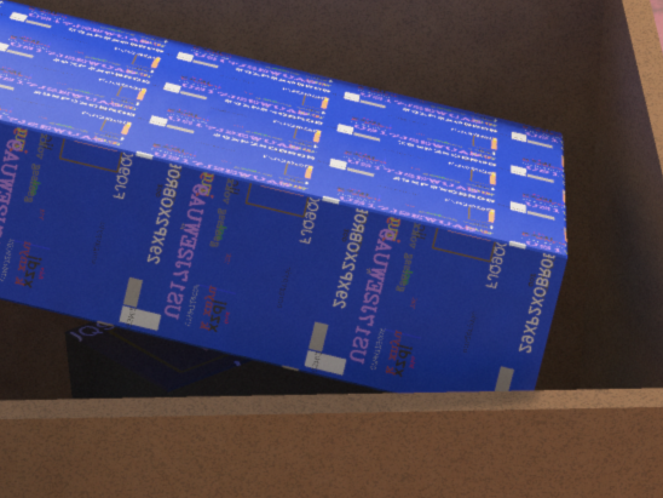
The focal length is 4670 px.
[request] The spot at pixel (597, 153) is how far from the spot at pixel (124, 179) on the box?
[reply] Roughly 1 foot.
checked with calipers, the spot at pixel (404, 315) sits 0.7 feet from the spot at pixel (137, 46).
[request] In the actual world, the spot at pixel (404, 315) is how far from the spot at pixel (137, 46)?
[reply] 0.7 feet.
